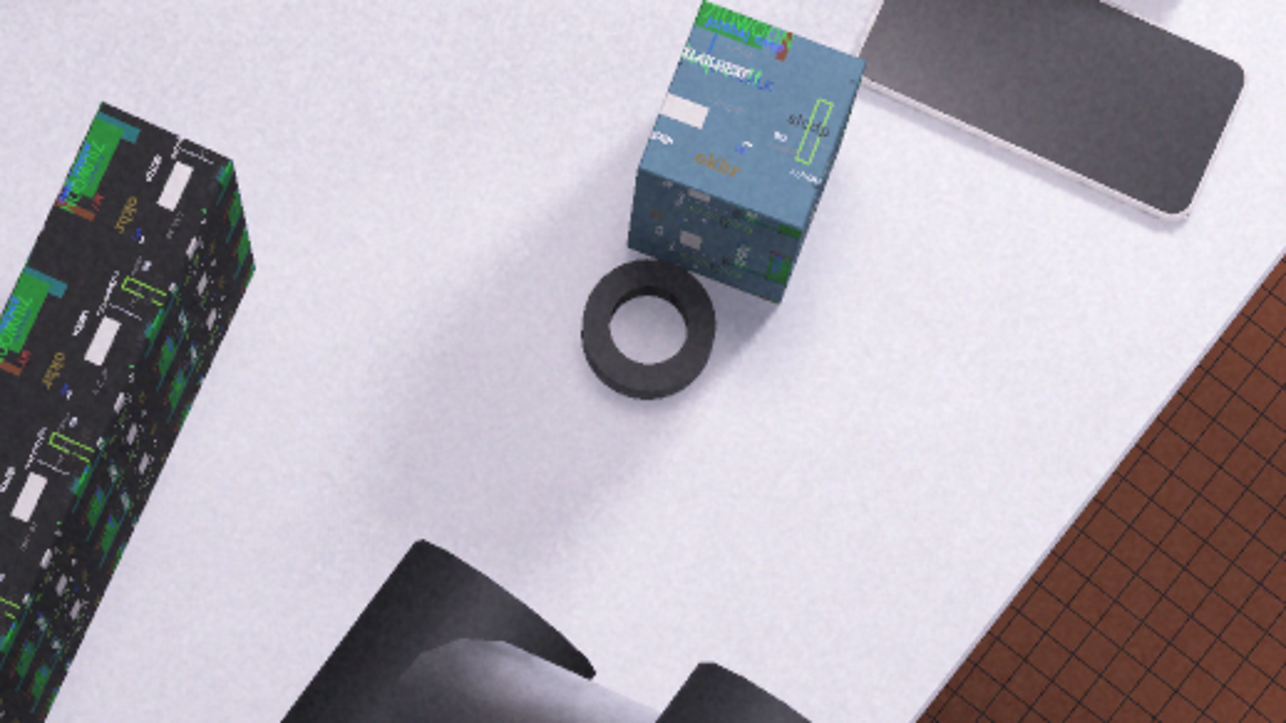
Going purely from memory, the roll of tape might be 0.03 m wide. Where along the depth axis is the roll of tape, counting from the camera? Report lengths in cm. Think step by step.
Real span ≈ 5.3 cm
Endpoints: (582, 329), (713, 329)
Span in the image = 713 - 582 = 131 px
Focal length ≈ 4770 px
Depth = focal length × real span / span in the image = 4770 × 5.3 / 131 = 193.0 cm
